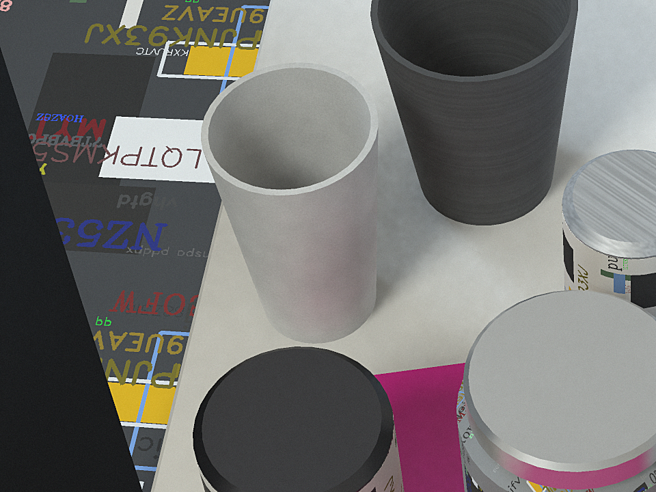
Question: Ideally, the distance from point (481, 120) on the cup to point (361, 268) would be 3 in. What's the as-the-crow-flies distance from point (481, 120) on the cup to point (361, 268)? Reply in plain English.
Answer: Around 3.2 in.

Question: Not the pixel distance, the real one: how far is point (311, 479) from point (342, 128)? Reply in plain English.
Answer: Around 7.7 in, point to point.

